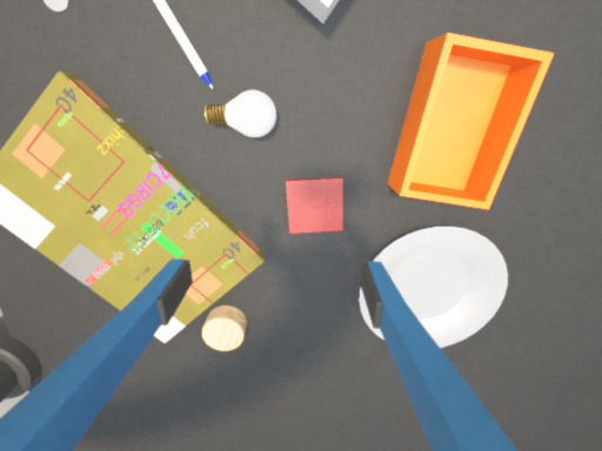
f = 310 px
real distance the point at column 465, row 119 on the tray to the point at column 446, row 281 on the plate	16.8 cm.
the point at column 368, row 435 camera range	43.8 cm.
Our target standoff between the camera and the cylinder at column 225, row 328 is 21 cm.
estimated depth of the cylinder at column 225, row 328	33.4 cm.
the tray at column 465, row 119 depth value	27.1 cm.
